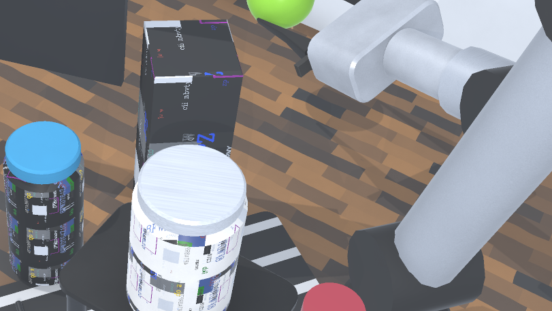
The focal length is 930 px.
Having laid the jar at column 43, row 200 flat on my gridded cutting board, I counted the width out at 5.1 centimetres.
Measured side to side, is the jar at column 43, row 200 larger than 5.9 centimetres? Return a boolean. False
